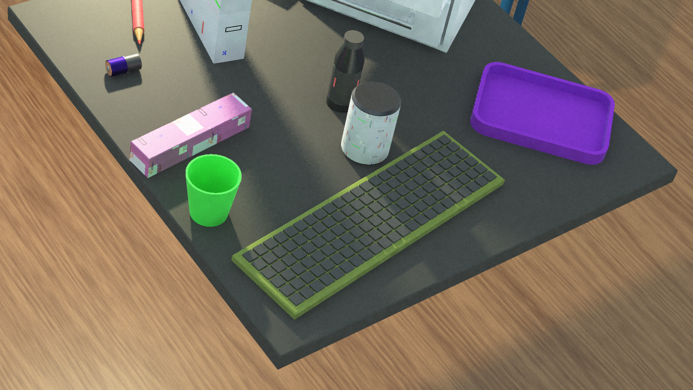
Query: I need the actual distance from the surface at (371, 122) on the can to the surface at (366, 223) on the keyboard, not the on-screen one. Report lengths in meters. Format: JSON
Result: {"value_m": 0.15}
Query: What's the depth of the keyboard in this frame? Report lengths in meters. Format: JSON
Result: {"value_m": 1.95}
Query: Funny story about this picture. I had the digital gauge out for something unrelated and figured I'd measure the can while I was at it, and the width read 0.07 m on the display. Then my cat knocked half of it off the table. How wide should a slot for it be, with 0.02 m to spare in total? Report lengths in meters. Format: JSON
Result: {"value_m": 0.09}
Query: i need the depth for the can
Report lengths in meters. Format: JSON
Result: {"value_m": 1.9}
